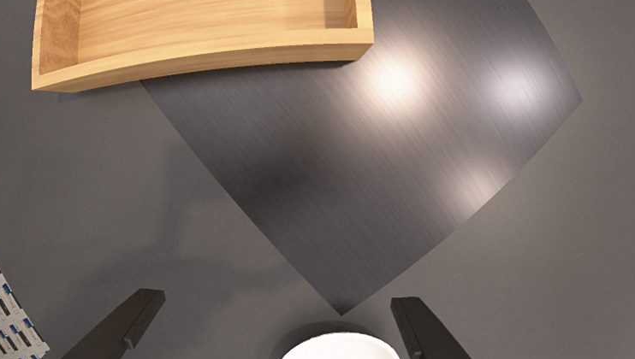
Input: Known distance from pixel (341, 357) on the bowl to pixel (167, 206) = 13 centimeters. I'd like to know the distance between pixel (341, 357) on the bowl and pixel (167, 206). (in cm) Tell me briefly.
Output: It's 13 centimeters, as stated.
